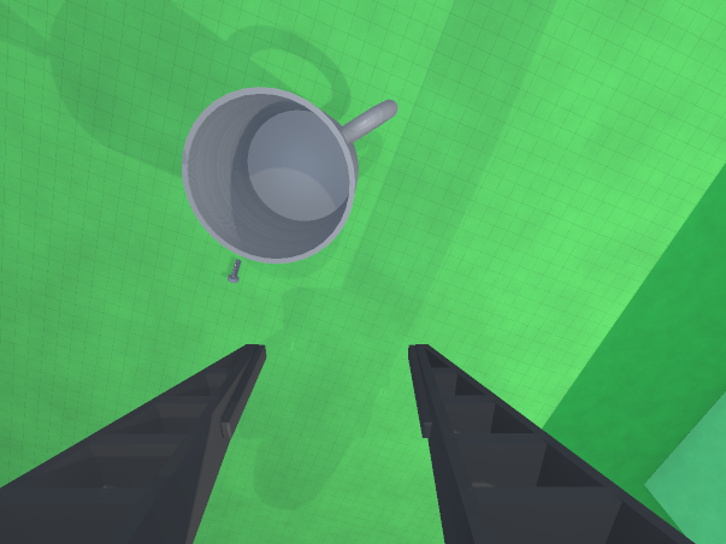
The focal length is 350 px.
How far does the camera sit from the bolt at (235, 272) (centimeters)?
31 cm

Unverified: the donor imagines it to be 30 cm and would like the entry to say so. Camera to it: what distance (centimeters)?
31 cm

